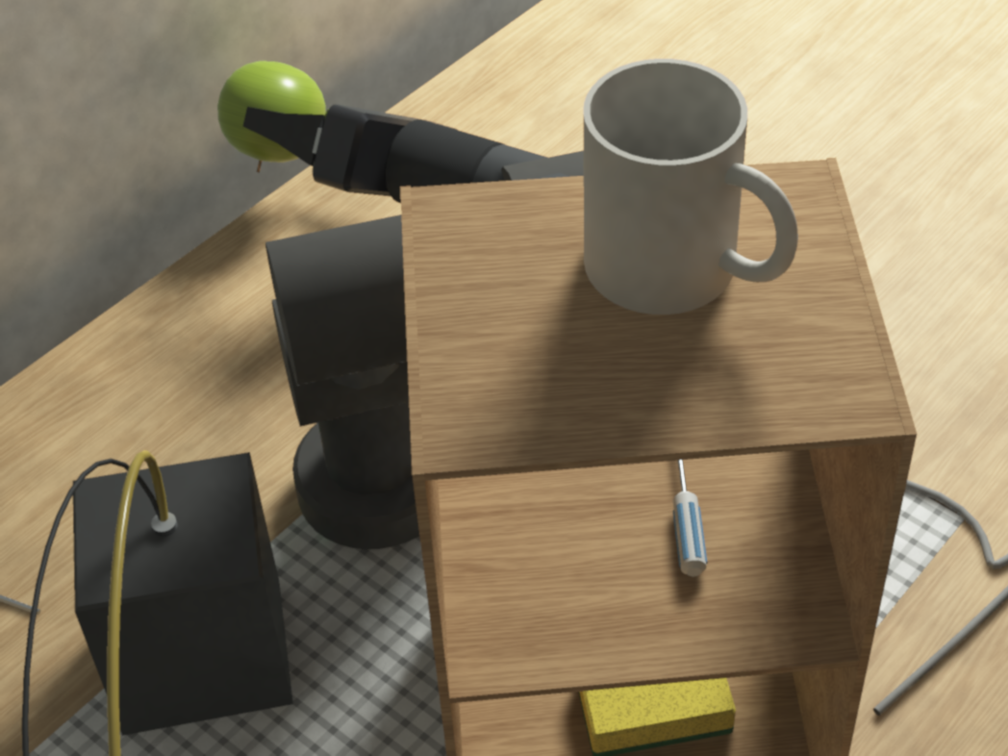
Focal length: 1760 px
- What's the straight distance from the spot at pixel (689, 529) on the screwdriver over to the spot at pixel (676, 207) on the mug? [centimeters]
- 24.2 cm
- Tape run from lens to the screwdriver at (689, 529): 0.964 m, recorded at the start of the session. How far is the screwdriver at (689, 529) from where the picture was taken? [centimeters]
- 96.4 cm
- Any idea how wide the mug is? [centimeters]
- 9 cm
